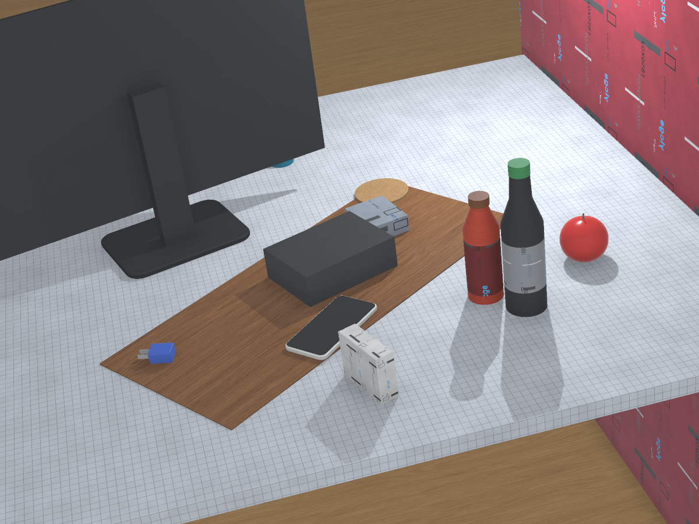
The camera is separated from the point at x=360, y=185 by 2.16m.
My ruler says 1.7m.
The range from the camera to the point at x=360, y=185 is 1.7m.
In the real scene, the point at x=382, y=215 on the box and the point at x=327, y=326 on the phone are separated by 0.23m, point to point.
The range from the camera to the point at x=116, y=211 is 1.57m.
